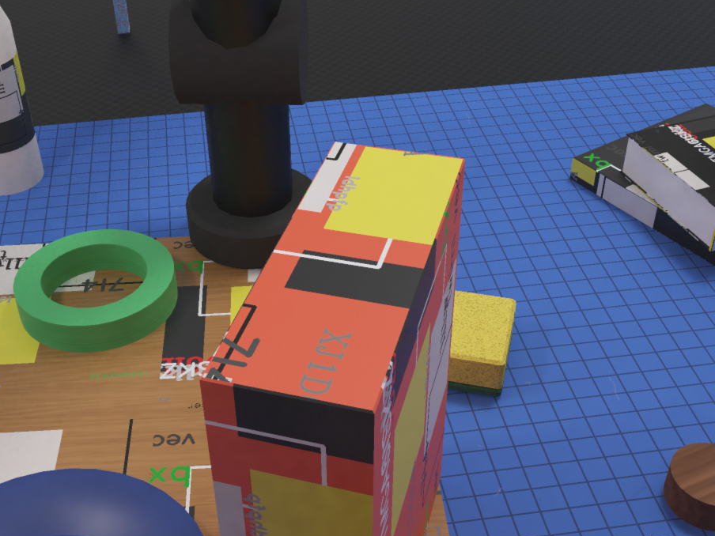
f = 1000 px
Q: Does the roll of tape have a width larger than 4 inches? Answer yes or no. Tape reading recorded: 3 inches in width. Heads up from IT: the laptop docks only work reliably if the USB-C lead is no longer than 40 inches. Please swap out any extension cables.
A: no
